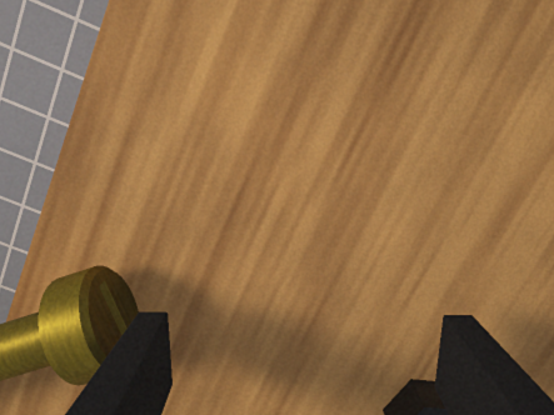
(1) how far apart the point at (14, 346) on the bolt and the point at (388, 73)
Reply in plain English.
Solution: Close to 125 mm.
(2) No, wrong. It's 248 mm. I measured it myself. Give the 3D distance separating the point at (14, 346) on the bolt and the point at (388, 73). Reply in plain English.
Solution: 248 mm, as you mentioned.
